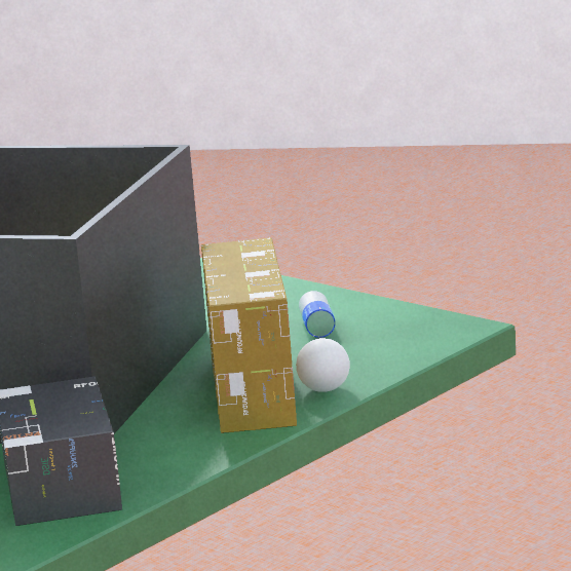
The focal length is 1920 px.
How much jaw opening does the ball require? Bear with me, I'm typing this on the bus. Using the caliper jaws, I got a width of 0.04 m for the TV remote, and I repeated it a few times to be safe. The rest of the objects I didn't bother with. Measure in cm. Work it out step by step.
Depth: about 151.7 cm
Edge pixels: (296, 365), (349, 365)
Apparent span = 349 - 296 = 53 px
Physical span = depth * apparent span / focal length = 151.7 * 53 / 1920 = 4.2 cm
